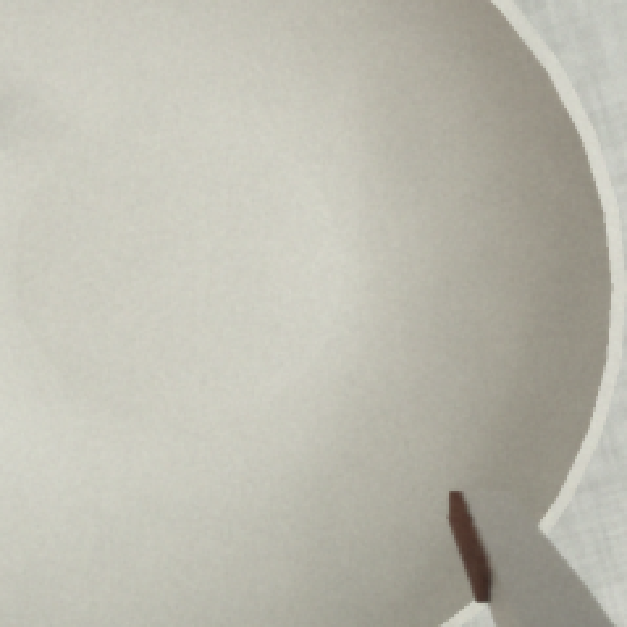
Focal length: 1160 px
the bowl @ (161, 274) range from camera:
0.273 metres
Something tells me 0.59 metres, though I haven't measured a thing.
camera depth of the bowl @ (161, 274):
0.273 metres
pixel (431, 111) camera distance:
0.254 metres
